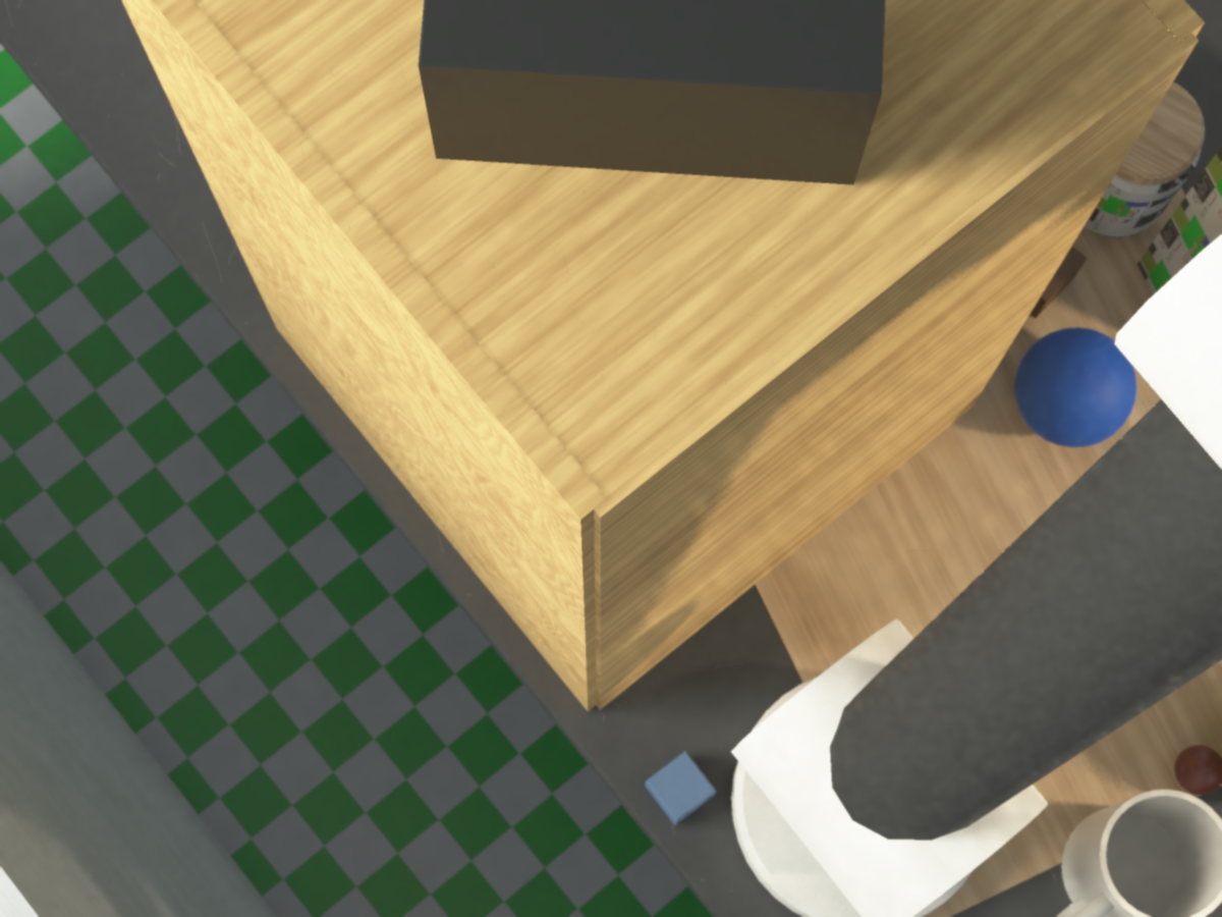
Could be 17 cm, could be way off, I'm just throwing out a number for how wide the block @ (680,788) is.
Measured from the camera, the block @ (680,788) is 131 cm away.
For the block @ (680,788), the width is 3 cm.
